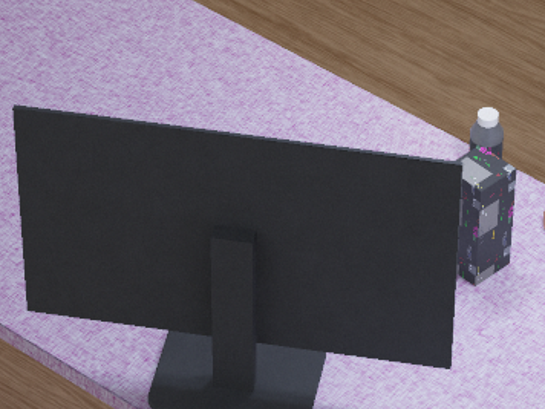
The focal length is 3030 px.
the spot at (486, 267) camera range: 13.9 feet
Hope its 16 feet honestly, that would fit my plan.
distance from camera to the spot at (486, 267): 13.9 feet
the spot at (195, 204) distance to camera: 12.8 feet
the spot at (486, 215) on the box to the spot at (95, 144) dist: 2 feet
